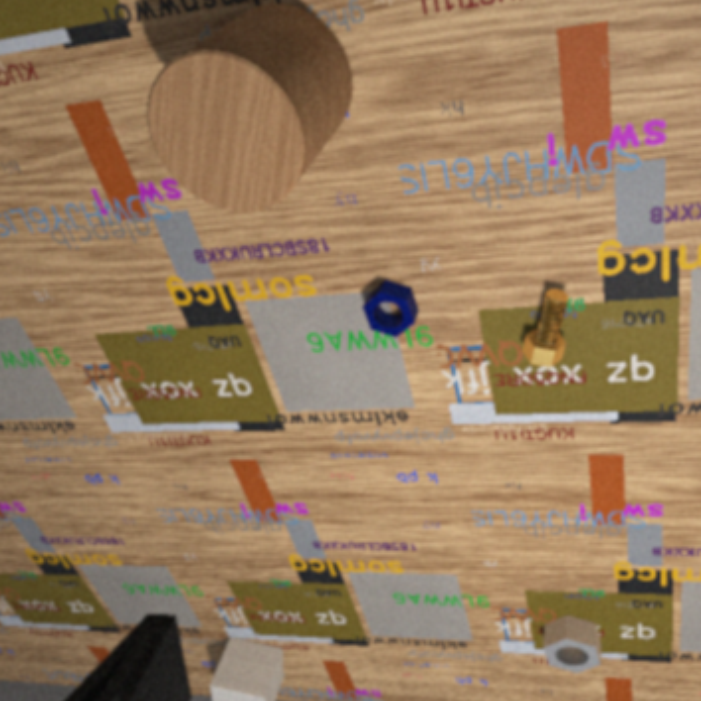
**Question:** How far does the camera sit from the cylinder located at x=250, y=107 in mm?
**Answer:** 290mm.

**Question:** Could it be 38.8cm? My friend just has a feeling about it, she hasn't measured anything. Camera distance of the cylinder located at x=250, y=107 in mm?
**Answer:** 290mm.

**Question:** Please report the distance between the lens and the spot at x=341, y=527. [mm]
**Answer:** 543mm.

